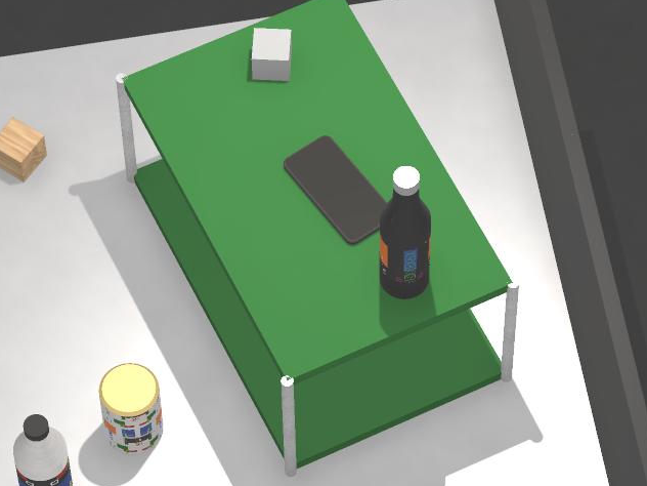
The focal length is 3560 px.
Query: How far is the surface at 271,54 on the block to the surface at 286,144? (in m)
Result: Looks like 0.11 m.
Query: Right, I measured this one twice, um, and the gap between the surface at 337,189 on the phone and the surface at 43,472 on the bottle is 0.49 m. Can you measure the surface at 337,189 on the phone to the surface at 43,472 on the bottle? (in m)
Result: 0.49 m
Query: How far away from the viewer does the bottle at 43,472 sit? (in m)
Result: Depth: 4.22 m.
